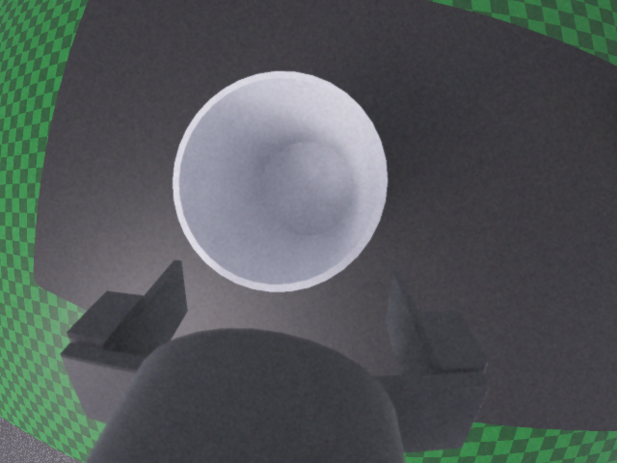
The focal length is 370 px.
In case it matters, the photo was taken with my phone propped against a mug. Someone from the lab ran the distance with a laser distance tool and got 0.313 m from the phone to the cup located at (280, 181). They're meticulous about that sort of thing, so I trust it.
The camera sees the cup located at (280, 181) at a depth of 0.313 m.
